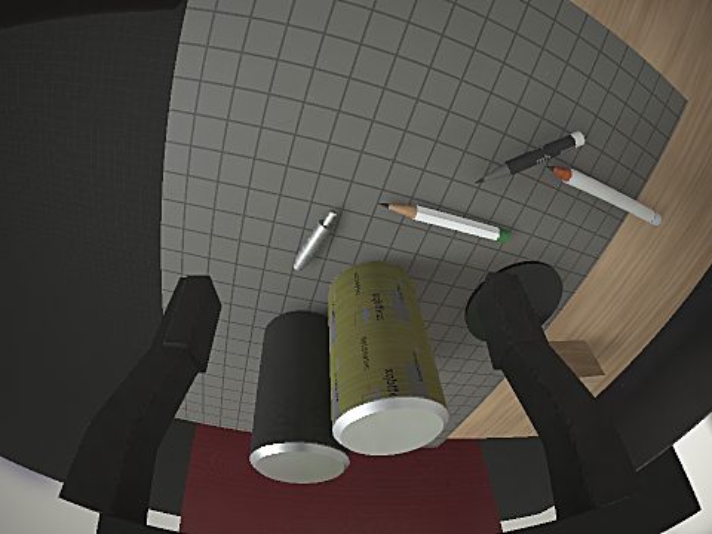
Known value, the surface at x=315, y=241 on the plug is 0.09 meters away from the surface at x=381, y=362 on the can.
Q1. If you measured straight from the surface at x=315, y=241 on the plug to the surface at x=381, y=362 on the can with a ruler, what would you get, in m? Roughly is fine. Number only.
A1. 0.09

